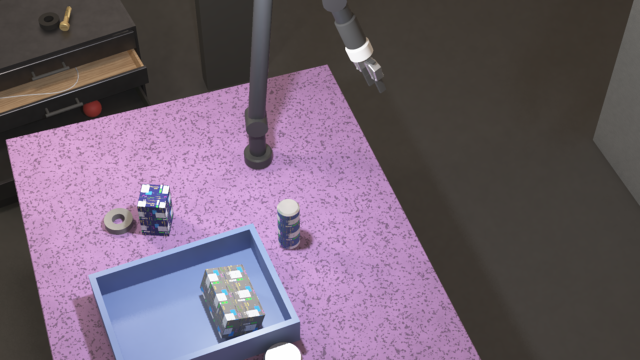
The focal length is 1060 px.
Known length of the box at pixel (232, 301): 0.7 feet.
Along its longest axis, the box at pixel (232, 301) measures 0.7 feet.
